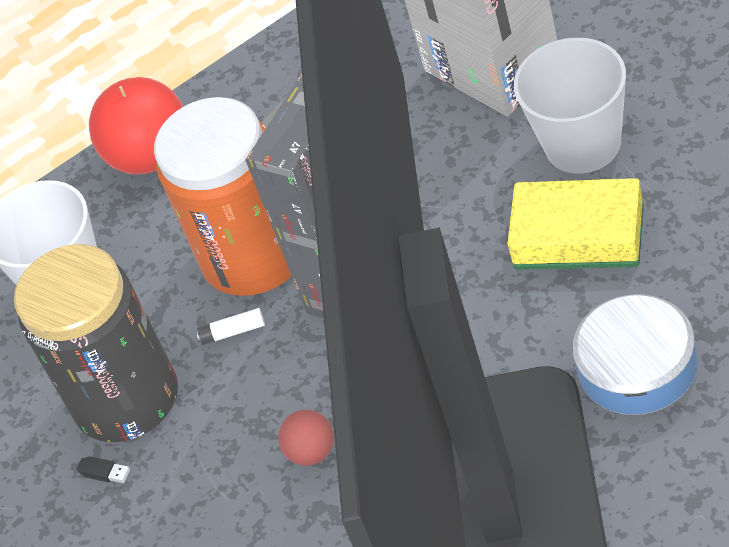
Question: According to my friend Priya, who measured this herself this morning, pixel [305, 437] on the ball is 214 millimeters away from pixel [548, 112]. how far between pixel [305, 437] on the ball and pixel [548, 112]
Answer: You said it's 214 millimeters.

